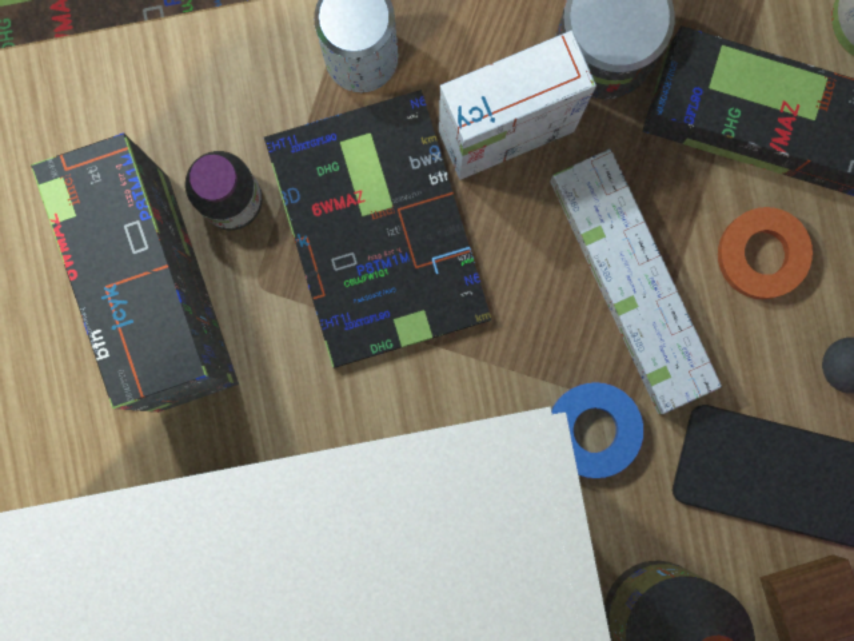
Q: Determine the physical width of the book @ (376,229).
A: 0.12 m
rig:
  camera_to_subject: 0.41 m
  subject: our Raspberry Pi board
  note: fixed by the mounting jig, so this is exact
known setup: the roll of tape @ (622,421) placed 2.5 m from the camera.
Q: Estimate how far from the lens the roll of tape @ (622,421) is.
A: 2.5 m
